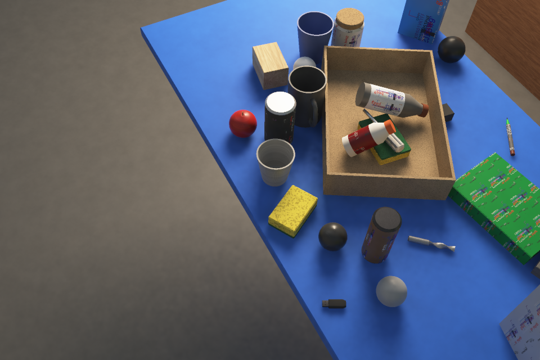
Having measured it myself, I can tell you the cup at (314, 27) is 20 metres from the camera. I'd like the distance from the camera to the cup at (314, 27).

That 20 metres doesn't fit this picture. I'd estimate 1.376 metres.

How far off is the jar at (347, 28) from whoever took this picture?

approx. 1.311 metres

